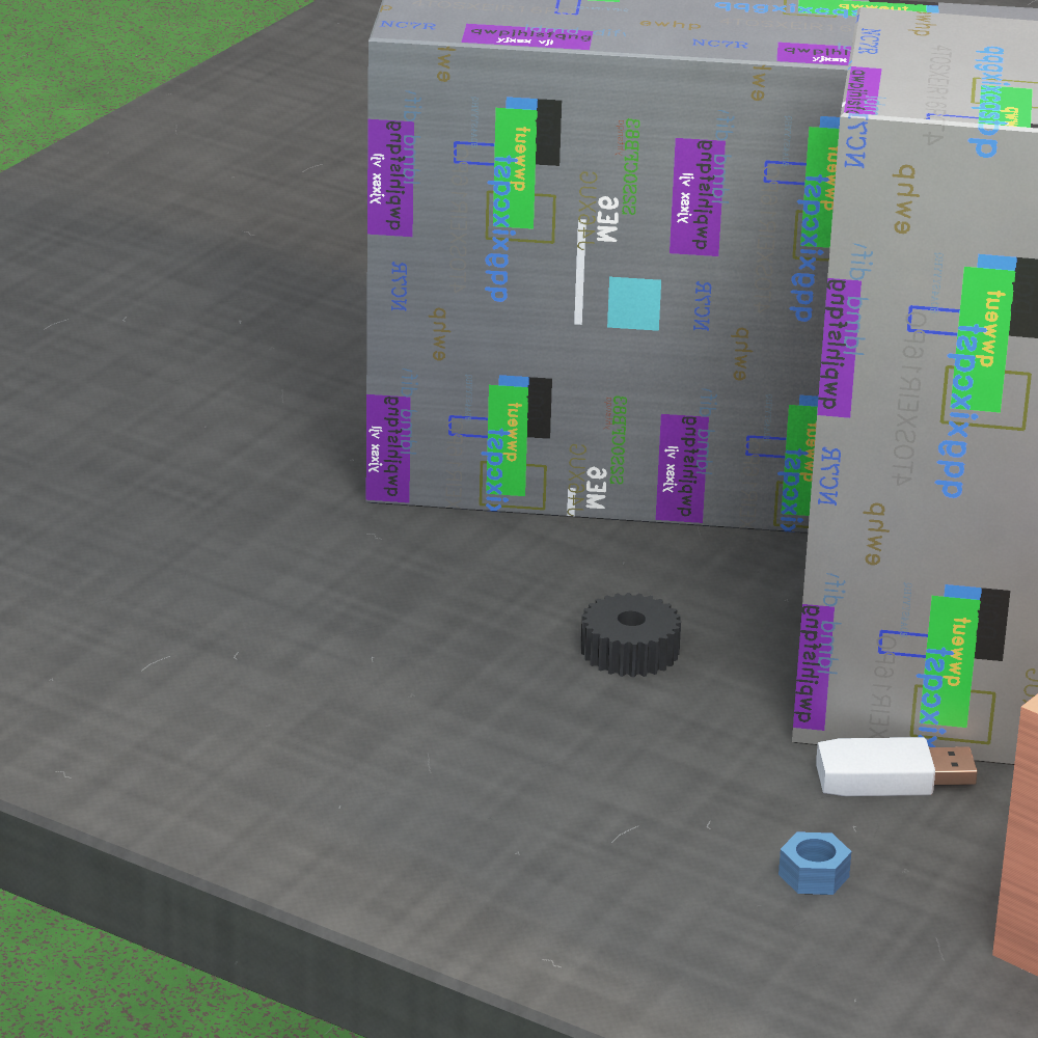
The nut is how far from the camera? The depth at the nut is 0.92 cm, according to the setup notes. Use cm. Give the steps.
0.92 cm can't be right, so I'll go by the picture.
Actual size ≈ 1.8 cm
Opposite edges: (780, 862), (849, 864)
Size in the image = √((849 - 780)² + (864 - 862)²) = 69 px
Focal length ≈ 3540 px
Depth = focal length × actual size / size in the image = 3540 × 1.8 / 69 = 92.3 cm
